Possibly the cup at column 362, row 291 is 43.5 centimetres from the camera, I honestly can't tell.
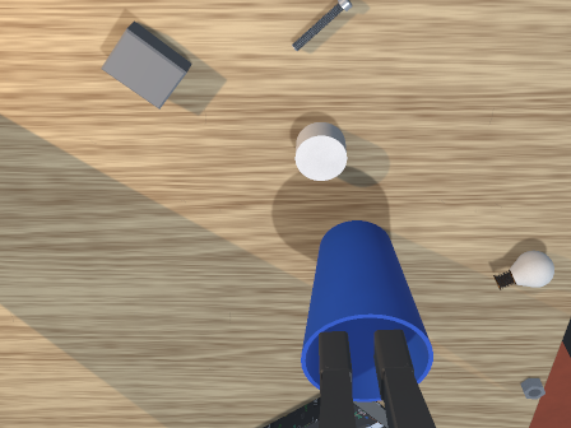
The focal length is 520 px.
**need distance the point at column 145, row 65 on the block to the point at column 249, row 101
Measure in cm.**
7.2

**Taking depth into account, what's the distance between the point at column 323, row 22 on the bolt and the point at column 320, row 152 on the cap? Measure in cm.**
8.5

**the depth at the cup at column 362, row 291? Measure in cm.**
33.7

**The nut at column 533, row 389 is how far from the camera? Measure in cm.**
51.3

